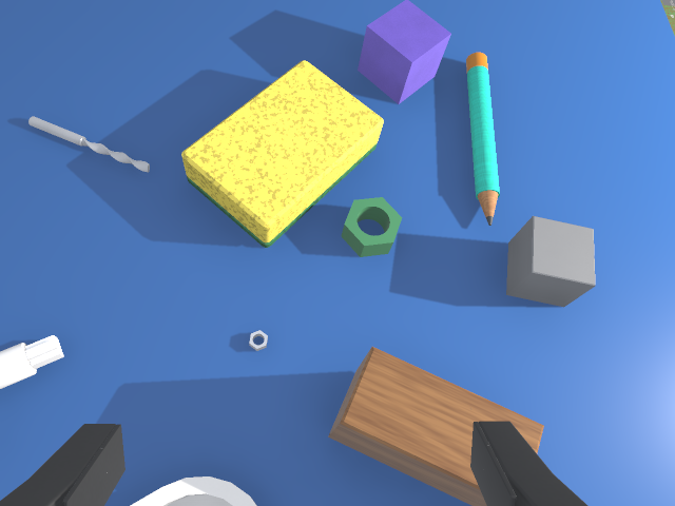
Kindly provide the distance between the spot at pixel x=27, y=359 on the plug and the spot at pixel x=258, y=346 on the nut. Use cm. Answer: 11.9
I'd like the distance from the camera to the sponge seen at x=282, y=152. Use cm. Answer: 33.6
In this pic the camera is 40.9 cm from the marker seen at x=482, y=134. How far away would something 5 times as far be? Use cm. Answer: 204.5
